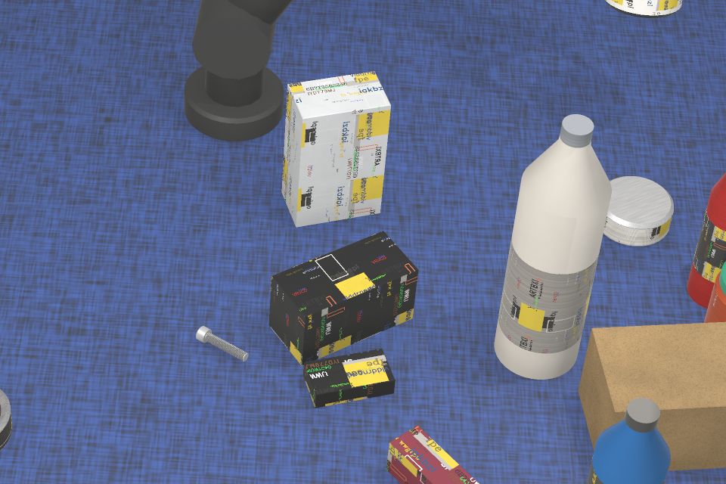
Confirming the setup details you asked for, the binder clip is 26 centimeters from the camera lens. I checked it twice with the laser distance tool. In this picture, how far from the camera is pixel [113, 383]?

Approx. 204 centimeters.

